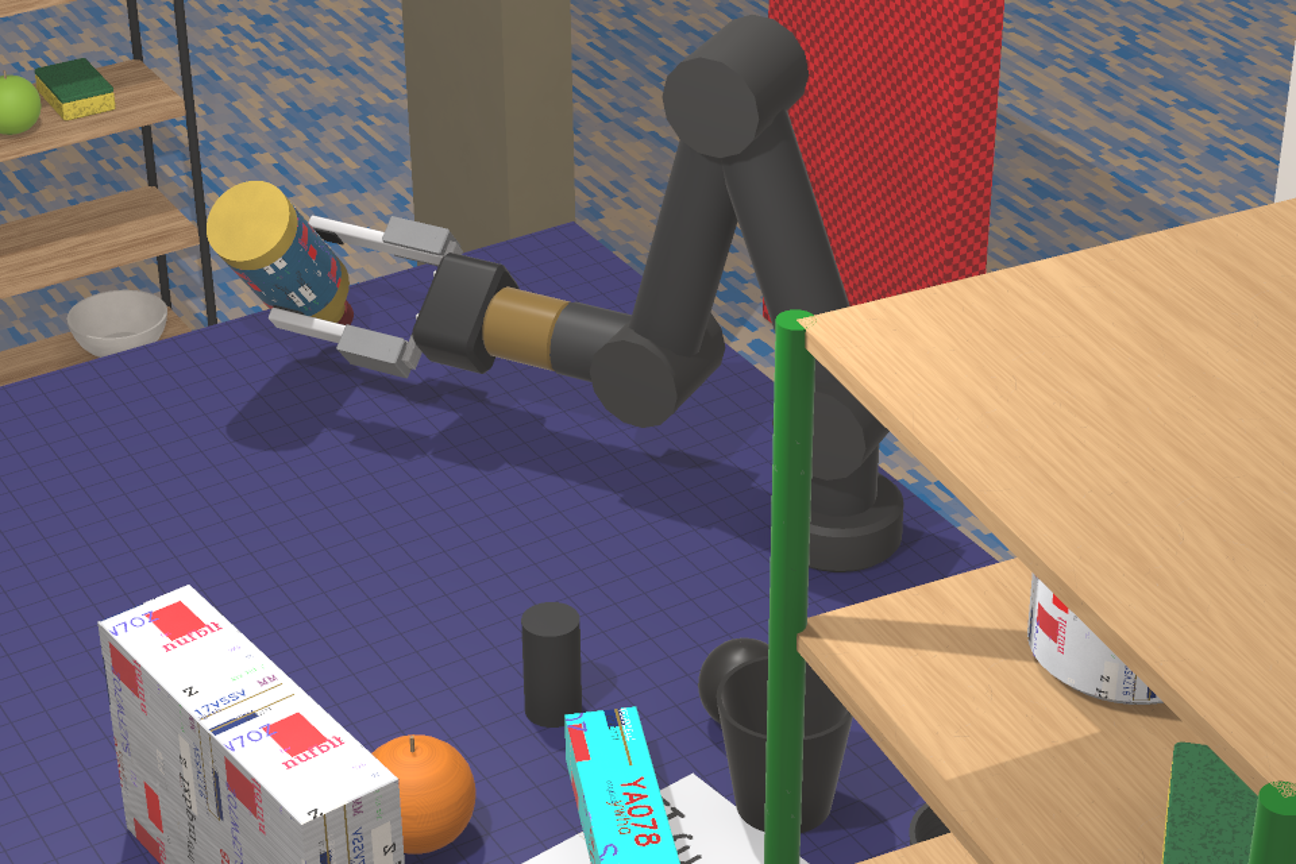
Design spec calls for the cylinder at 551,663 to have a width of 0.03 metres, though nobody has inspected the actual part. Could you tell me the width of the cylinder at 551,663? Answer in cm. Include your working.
Distance from the camera ≈ 165.5 cm
Endpoints: (522, 665), (579, 664)
Span in the image = √((579 - 522)² + (665 - 664)²) = 57 px
Focal length ≈ 2720 px
Real span = distance from the camera × span in the image / focal length = 165.5 × 57 / 2720 = 3.5 cm
